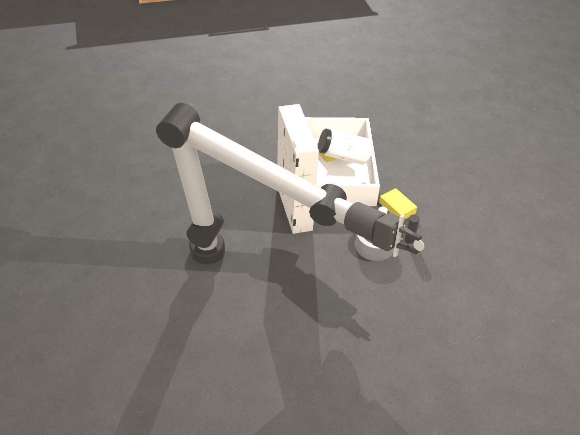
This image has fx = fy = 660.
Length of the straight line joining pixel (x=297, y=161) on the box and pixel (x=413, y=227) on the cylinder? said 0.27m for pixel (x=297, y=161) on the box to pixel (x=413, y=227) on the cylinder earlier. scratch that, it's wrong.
Around 0.36m.
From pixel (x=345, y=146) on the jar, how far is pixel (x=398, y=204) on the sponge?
Around 0.21m.
